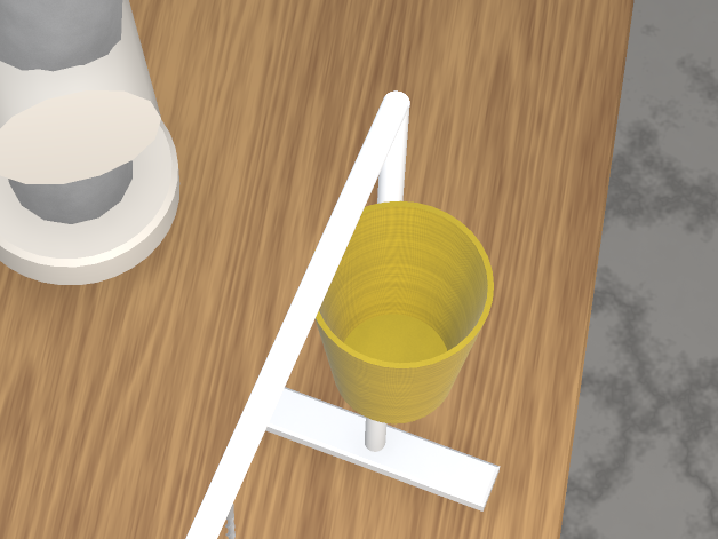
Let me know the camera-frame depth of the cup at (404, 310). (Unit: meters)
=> 1.44
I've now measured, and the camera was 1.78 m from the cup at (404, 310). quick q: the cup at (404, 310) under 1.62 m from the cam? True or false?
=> False
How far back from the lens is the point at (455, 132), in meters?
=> 2.31
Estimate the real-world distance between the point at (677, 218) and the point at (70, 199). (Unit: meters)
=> 1.52
